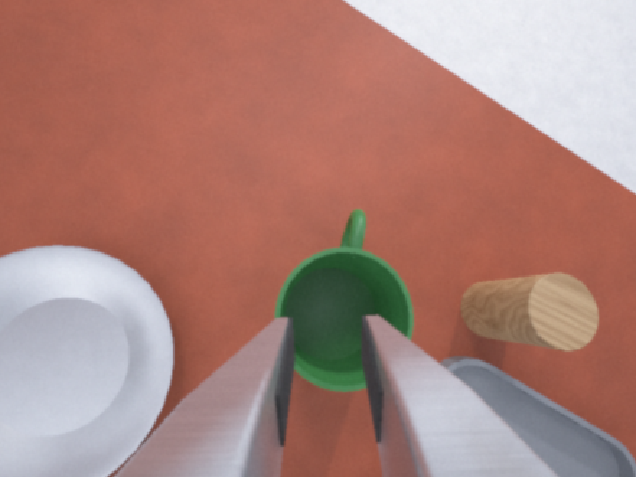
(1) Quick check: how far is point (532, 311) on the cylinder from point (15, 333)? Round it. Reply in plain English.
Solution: They're about 36 centimeters apart.
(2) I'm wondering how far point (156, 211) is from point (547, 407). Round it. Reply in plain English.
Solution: My estimate is 38 centimeters.
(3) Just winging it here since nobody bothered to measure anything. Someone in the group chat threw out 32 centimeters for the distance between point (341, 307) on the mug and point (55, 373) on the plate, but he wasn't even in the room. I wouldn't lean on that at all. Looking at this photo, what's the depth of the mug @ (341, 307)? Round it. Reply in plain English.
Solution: Depth: 24 centimeters.
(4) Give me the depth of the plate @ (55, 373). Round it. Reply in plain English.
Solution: 22 centimeters or so.
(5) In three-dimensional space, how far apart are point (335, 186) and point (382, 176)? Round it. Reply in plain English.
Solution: Roughly 5 centimeters.
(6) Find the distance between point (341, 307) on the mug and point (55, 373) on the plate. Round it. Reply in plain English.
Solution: Roughly 22 centimeters in a straight line.
